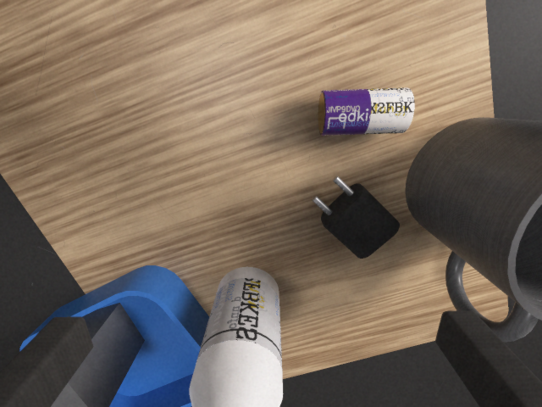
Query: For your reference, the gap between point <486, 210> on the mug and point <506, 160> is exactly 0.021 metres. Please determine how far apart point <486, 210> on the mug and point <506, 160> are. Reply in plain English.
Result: I get 0.021 metres.
